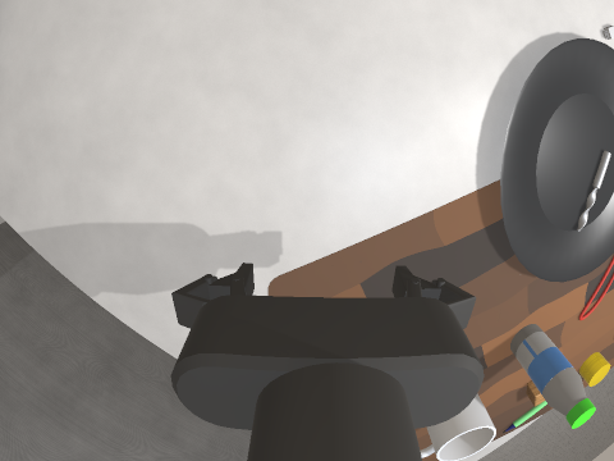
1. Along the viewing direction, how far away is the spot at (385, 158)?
Roughly 23.9 centimeters.
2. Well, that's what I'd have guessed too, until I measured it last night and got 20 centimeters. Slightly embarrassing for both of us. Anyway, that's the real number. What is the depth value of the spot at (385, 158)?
20 centimeters.
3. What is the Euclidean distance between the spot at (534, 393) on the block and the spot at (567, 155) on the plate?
Straight line: 26.1 centimeters.
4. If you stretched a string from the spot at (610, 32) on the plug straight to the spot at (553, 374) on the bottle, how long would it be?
I get 28.7 centimeters.
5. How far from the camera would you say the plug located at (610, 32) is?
Depth: 15.4 centimeters.
